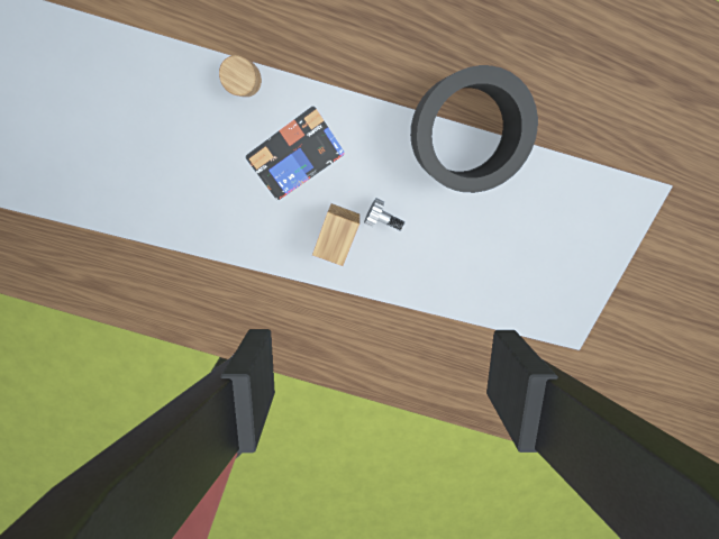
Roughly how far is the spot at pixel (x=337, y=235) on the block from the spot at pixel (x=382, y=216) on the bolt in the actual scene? 51 mm
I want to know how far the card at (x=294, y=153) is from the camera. 376 mm
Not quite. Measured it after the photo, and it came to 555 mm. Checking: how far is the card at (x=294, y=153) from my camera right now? 555 mm
